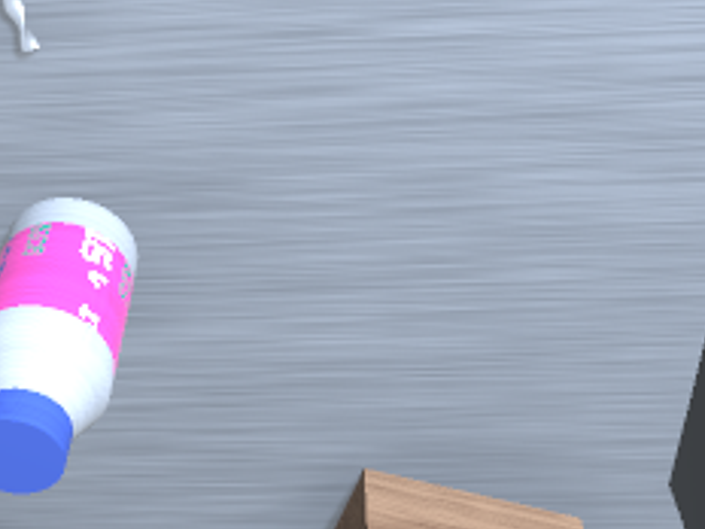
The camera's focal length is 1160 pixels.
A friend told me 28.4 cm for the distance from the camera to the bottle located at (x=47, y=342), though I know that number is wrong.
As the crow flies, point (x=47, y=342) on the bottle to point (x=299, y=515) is 18.8 cm.
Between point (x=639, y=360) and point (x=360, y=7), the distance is 17.8 cm.
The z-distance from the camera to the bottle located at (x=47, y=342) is 33.7 cm.
